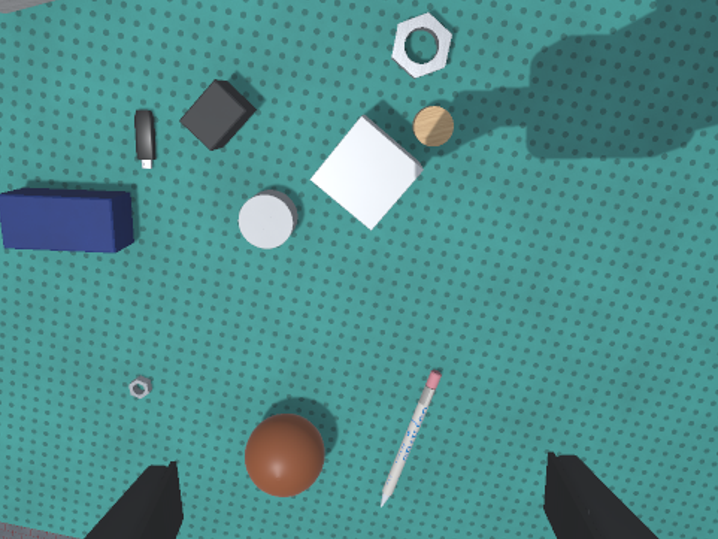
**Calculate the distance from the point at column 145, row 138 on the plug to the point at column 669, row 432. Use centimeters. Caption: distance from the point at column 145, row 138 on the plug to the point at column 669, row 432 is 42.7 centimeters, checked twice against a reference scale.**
42.7

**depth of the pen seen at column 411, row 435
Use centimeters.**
43.6

